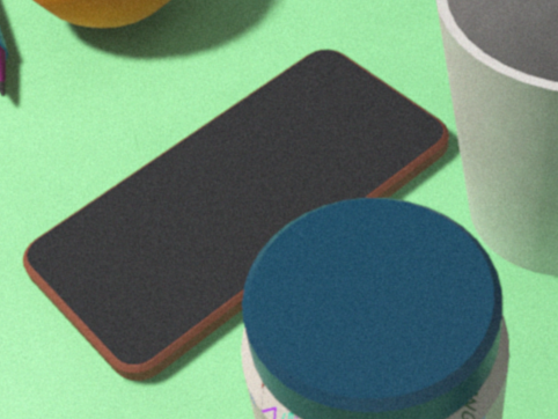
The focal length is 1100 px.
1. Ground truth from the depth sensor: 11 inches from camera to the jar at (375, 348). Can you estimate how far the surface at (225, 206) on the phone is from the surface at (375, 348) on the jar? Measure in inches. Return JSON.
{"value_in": 8.1}
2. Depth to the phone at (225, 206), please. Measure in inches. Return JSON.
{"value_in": 18.8}
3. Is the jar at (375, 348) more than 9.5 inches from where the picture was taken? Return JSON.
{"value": true}
